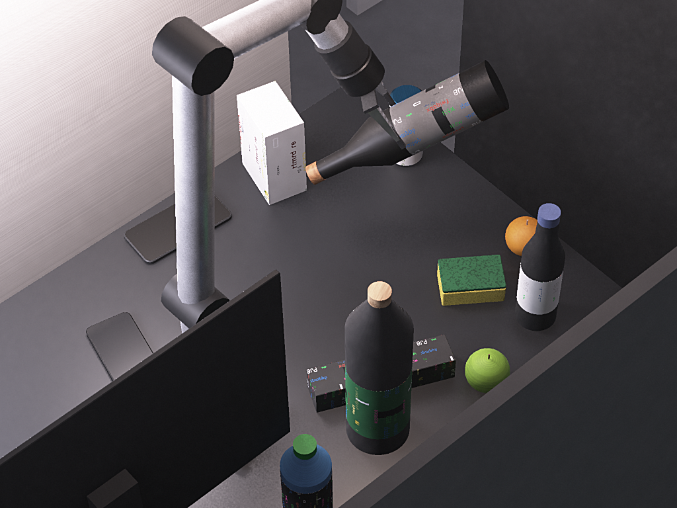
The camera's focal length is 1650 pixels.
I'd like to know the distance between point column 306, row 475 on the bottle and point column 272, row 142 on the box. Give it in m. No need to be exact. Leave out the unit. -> 0.6
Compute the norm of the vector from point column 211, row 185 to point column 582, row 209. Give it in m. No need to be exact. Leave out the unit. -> 1
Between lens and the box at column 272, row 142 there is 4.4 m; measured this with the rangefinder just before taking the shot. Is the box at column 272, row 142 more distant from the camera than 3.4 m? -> Yep
